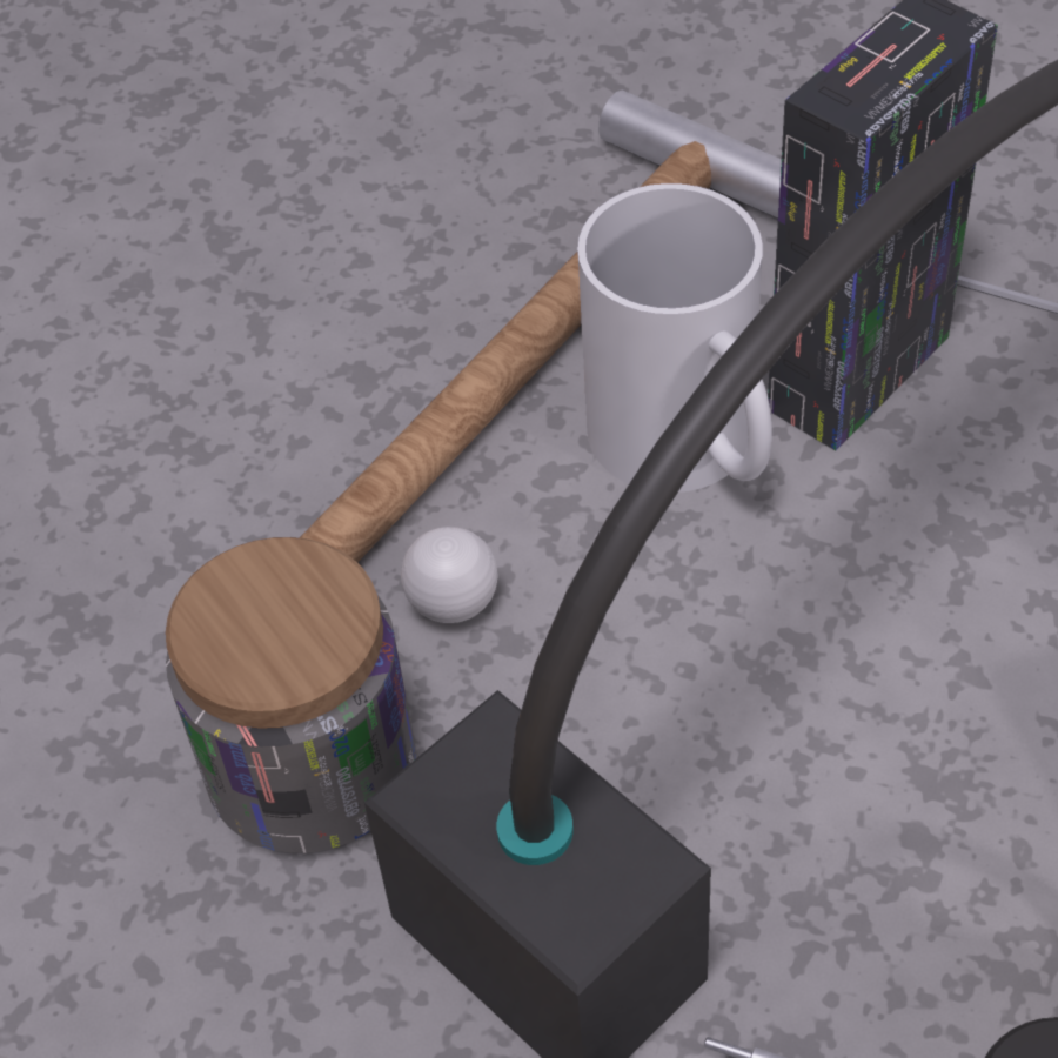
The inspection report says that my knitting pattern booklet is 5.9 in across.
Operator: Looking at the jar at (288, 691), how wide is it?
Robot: about 3.1 in
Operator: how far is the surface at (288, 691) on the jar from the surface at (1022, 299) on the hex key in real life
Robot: about 16.8 in
